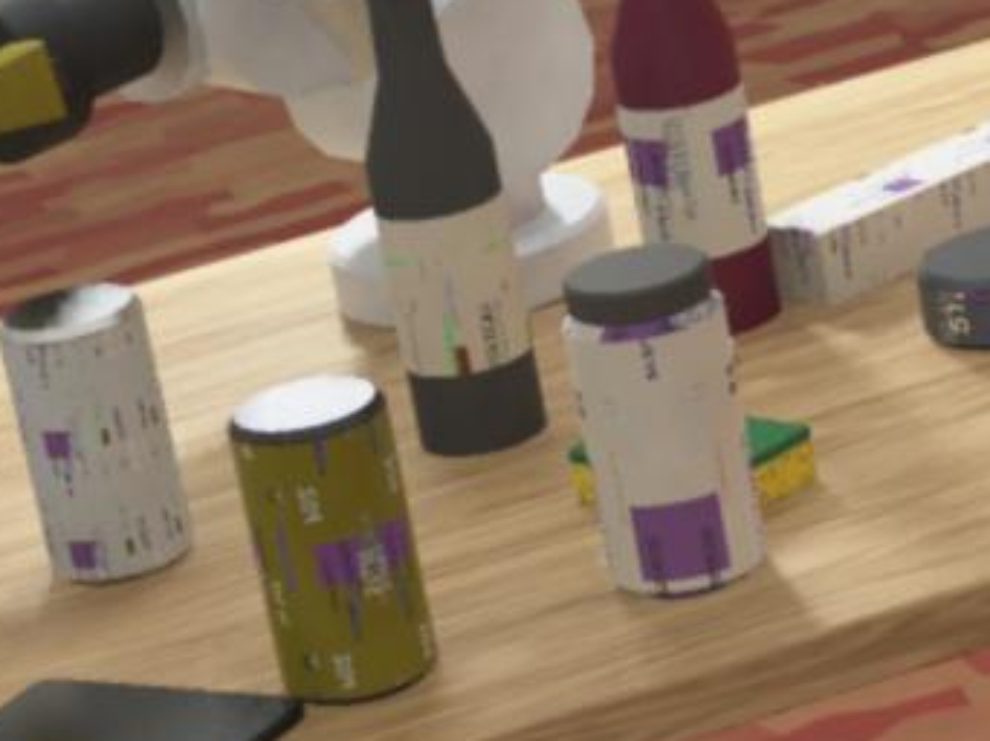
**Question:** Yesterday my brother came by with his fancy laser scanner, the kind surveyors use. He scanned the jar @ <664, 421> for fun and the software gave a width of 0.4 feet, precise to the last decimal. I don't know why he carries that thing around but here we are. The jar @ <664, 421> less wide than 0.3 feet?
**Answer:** no

